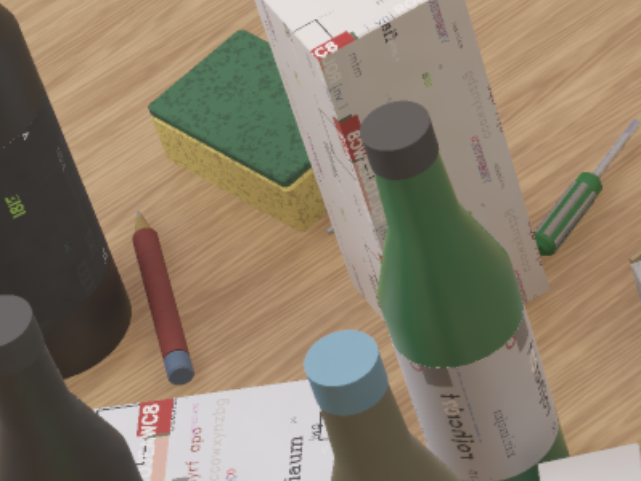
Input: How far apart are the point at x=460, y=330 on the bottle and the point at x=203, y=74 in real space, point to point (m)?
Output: 0.36 metres
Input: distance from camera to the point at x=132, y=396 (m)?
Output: 1.8 metres
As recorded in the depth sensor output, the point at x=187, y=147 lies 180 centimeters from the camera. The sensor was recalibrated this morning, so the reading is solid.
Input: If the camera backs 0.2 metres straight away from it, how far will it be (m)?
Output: 2 metres
